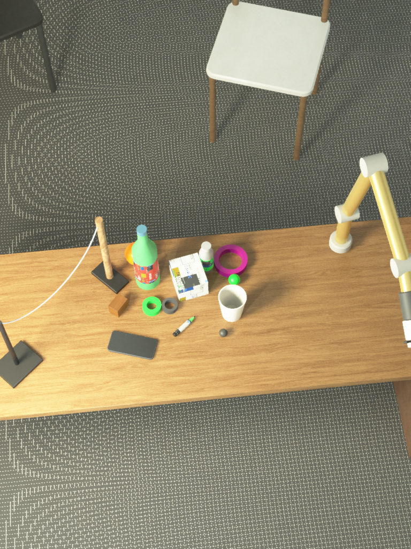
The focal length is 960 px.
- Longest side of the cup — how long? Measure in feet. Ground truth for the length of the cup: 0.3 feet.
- 0.3 feet
